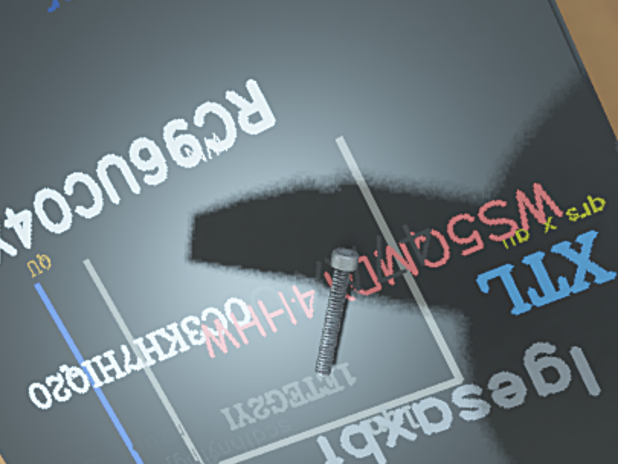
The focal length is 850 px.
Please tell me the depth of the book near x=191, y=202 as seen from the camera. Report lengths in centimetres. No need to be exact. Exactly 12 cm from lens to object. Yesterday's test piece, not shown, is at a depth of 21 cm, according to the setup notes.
You said it's 12 cm.
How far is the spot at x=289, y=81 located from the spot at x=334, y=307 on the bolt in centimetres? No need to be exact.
It comes to 3 cm.
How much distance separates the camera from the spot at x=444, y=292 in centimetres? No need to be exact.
That's 12 cm.
